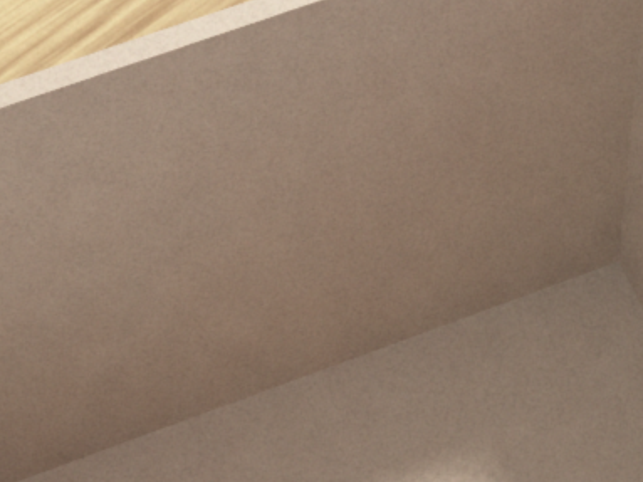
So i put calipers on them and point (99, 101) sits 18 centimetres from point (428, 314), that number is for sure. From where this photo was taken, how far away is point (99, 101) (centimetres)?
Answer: 54 centimetres
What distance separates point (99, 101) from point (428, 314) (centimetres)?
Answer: 18 centimetres
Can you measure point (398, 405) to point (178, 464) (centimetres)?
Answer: 7 centimetres
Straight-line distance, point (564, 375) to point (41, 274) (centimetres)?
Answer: 17.9 centimetres
